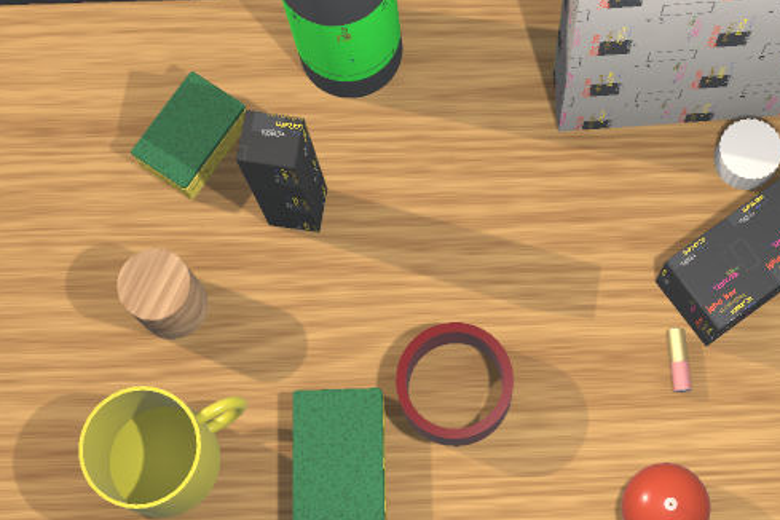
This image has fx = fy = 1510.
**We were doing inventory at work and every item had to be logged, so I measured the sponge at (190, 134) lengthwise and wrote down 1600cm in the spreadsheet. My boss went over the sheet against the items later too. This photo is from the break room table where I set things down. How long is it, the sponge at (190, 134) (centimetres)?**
Roughly 8.9cm. The 1600cm figure must have the wrong number or unit.

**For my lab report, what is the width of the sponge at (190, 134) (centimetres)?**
~6.3cm

